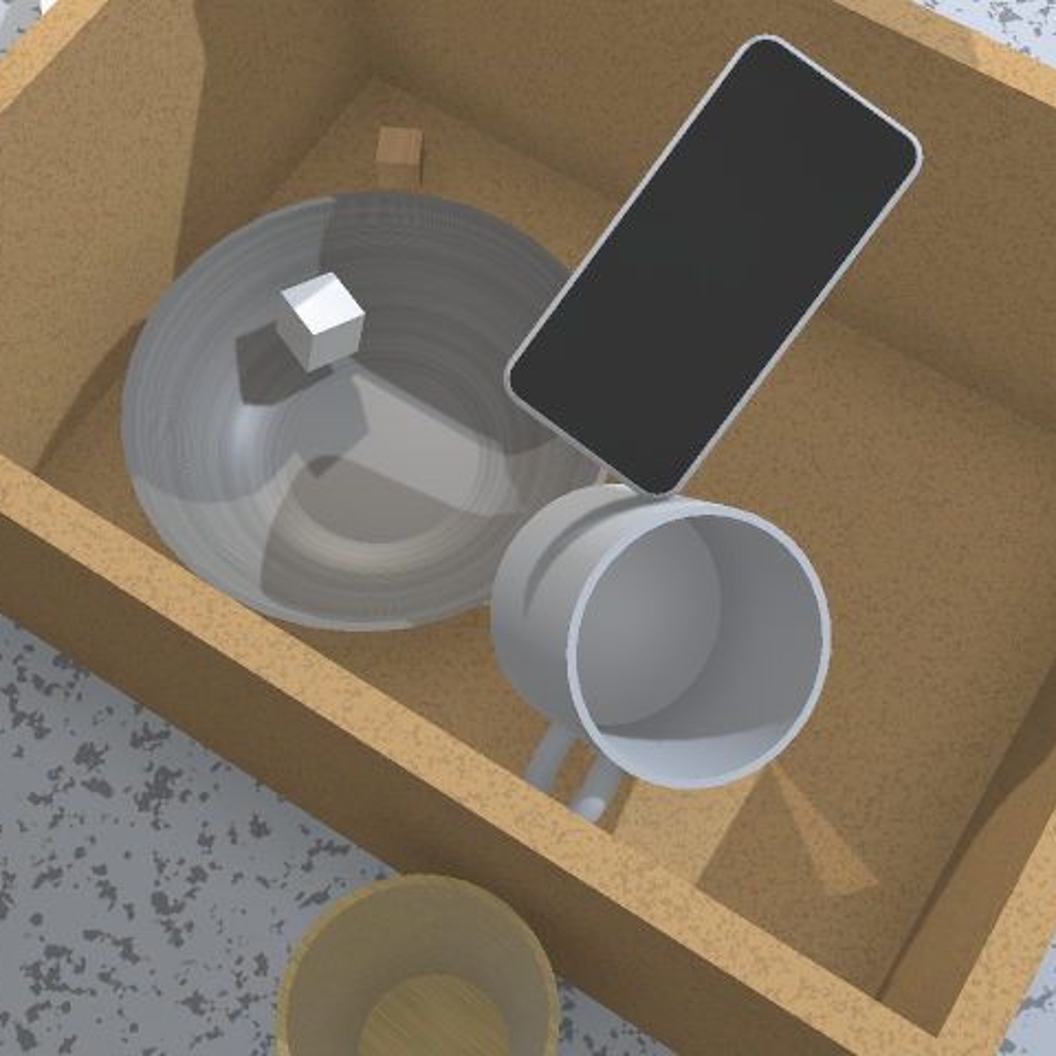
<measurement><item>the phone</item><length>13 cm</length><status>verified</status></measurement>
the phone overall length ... 13 cm
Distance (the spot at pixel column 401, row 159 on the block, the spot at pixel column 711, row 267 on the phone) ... 20.3 cm
